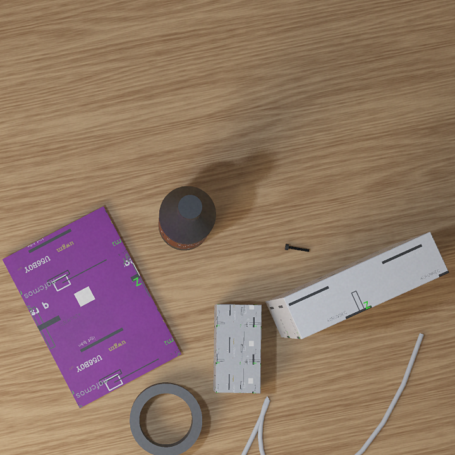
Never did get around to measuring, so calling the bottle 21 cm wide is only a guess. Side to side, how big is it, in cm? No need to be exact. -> 8
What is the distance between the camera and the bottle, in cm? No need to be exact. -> 169
